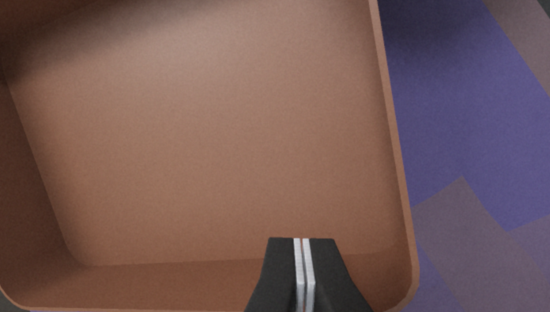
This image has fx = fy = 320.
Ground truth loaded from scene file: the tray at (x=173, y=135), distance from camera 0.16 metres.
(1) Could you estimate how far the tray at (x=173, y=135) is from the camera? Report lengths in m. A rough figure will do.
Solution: The camera sees the tray at (x=173, y=135) at a depth of 0.16 metres.
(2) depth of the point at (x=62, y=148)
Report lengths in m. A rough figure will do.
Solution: The camera sees the point at (x=62, y=148) at a depth of 0.19 metres.
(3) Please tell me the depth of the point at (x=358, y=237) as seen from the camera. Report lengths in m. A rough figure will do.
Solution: The point at (x=358, y=237) is at a depth of 0.14 metres.
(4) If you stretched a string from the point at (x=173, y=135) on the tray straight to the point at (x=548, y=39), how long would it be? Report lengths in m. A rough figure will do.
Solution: A straight line from the point at (x=173, y=135) on the tray to the point at (x=548, y=39) would be 0.16 metres long.
